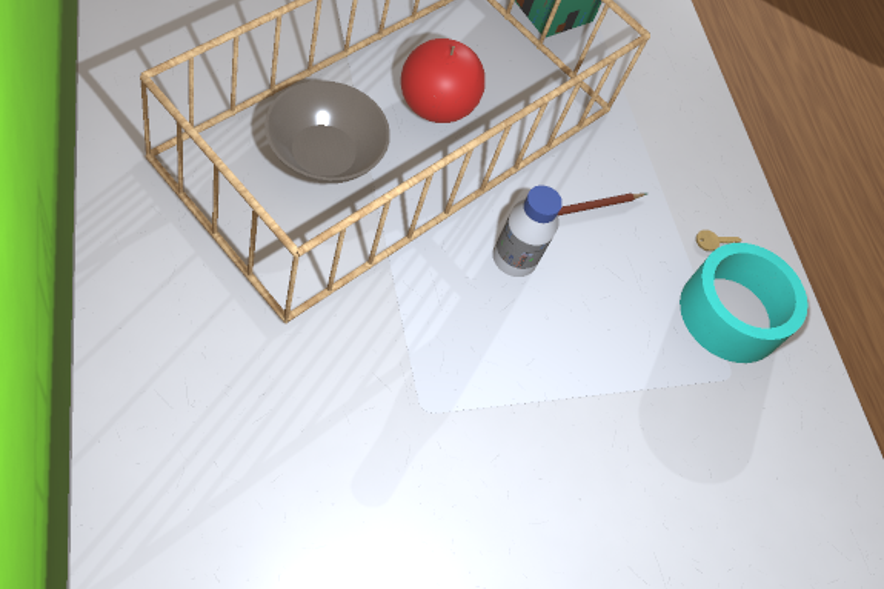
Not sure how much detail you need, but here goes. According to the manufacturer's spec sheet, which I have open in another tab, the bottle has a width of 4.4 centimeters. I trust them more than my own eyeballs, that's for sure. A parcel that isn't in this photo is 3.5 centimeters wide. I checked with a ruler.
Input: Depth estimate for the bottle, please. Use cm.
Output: 90.9 centimeters
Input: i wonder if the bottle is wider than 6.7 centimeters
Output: no
